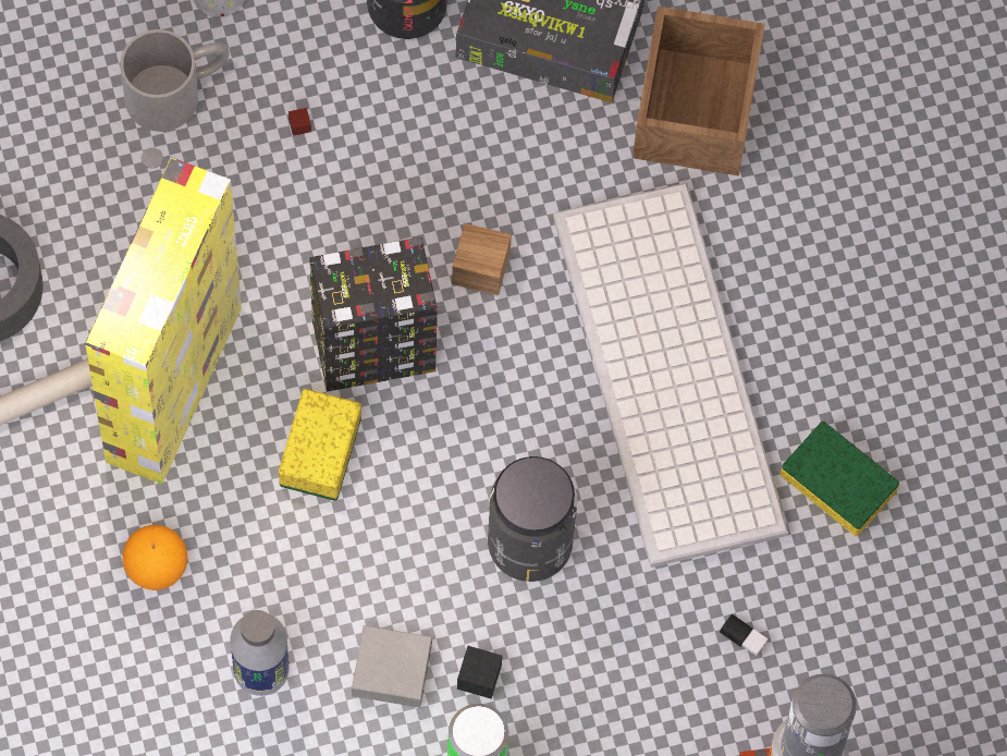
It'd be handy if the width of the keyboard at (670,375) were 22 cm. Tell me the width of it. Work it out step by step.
Depth ≈ 430.7 cm
Edges: (603, 393), (736, 355)
Apparent size = √((736 - 603)² + (393 - 355)²) = 138 px
Focal length ≈ 4650 px
Real size = depth × apparent size / focal length = 430.7 × 138 / 4650 = 12.8 cm
